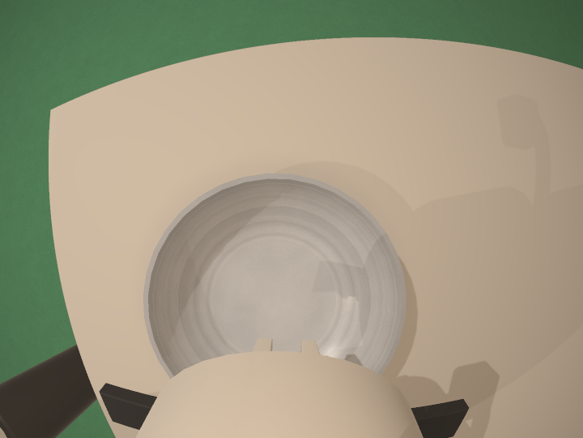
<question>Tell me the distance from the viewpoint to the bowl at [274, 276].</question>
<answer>The camera is separated from the bowl at [274, 276] by 0.18 meters.</answer>
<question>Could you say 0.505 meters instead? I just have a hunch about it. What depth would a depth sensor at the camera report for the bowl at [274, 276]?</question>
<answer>The depth of the bowl at [274, 276] is 0.18 meters.</answer>
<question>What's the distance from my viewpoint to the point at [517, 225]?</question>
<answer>Measured from the camera, the point at [517, 225] is 0.209 meters away.</answer>
